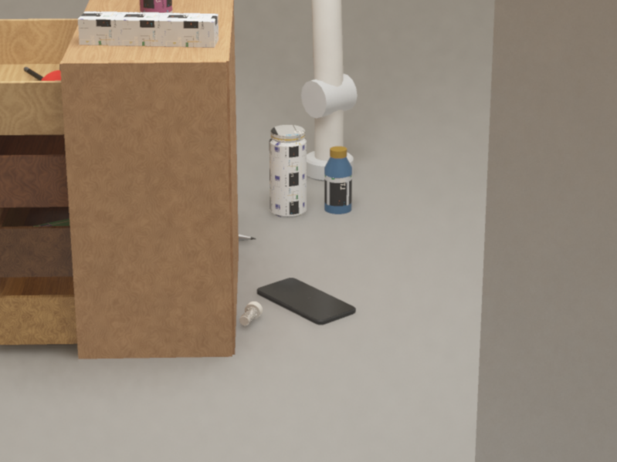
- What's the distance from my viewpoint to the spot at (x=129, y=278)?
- 2.12 metres
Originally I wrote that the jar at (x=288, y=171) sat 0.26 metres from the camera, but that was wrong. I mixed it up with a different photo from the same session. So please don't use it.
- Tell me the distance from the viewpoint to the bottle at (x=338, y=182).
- 2.67 metres
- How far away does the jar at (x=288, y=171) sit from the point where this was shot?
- 2.64 metres
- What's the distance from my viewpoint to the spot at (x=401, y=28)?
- 3.93 metres
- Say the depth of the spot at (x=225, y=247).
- 2.11 metres
